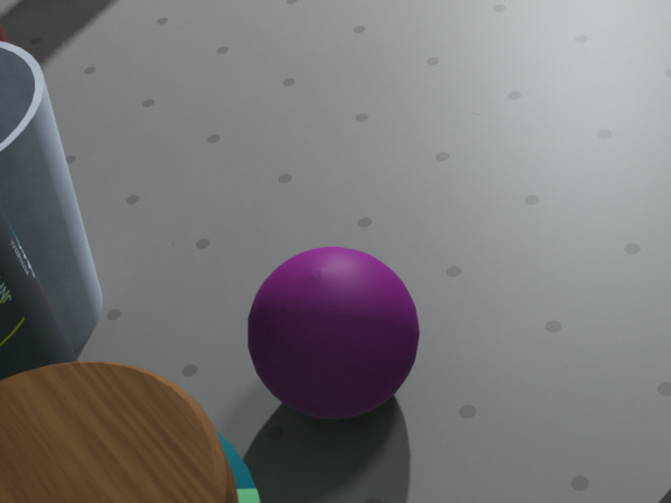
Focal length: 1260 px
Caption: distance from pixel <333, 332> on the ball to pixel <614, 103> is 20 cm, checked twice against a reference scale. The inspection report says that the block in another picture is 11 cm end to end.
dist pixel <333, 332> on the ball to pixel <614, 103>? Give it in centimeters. 20
